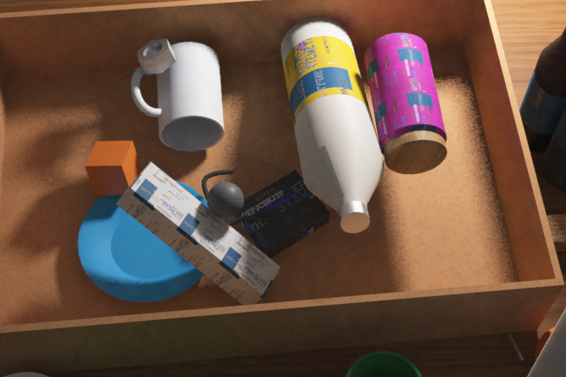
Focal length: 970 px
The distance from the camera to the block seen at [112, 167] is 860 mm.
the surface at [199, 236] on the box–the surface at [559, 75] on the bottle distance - 338 mm
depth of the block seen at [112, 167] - 860 mm
